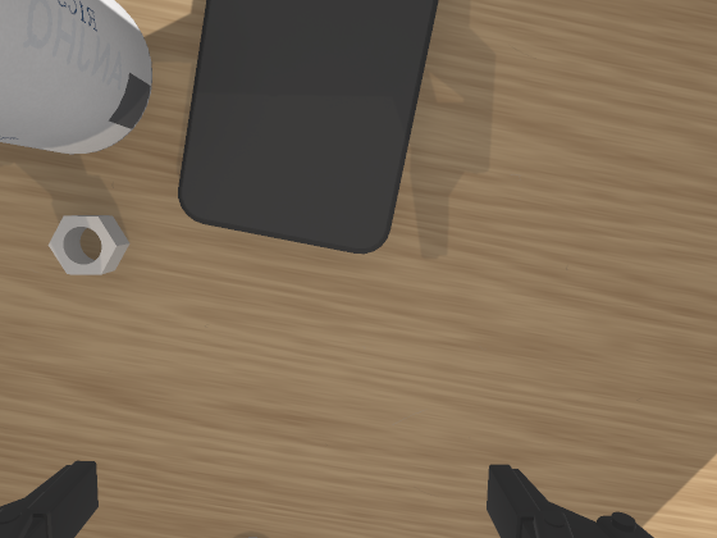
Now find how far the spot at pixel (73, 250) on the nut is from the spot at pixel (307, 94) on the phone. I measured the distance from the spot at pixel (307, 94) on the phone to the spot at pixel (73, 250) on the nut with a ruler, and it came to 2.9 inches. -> 2.9 inches
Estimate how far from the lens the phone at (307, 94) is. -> 4.5 inches
